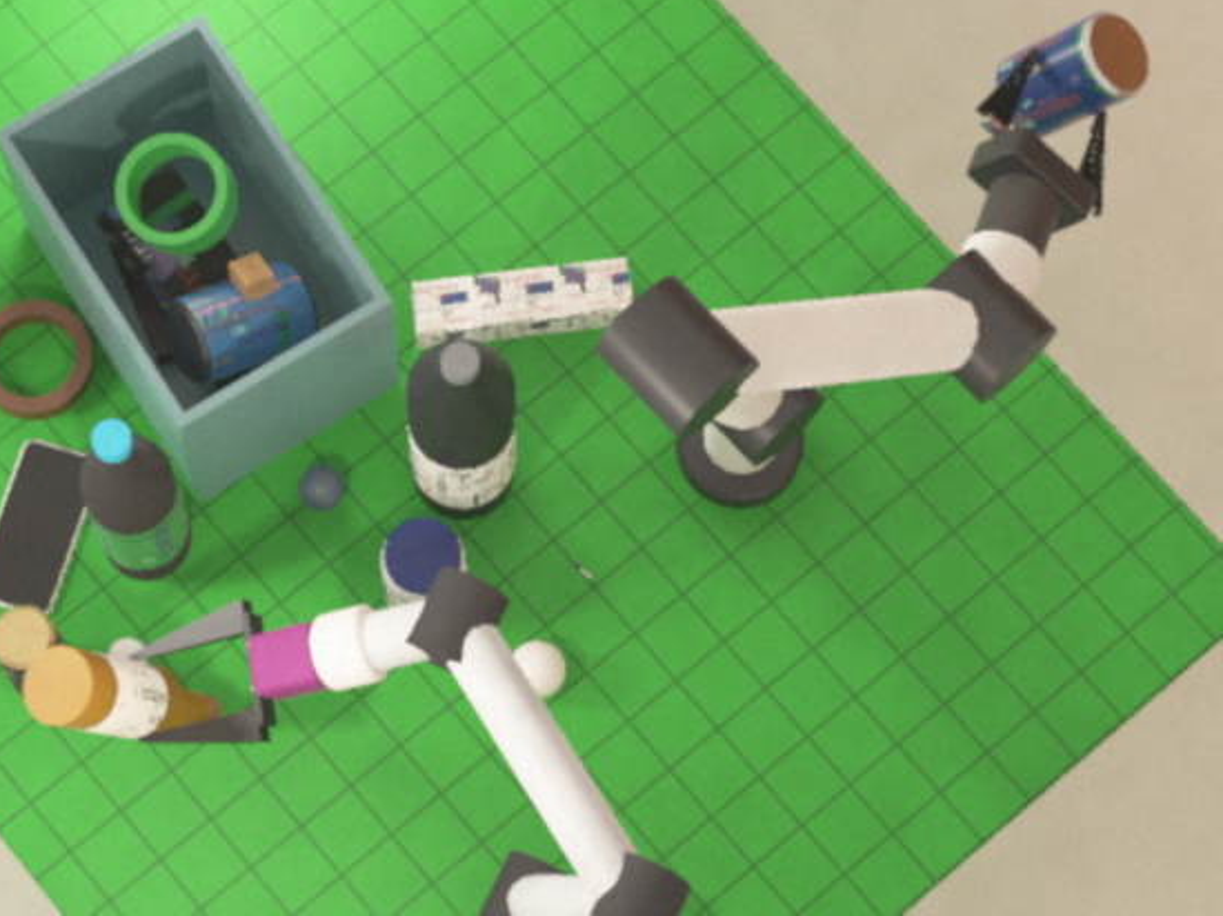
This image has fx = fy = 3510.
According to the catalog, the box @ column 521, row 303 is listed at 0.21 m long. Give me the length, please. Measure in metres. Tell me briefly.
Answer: 0.21 m.
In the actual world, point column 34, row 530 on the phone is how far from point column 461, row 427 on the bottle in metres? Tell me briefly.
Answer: 0.49 m
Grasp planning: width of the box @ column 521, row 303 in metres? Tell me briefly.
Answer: 0.06 m wide.
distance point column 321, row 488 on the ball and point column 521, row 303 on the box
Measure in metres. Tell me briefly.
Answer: 0.26 m
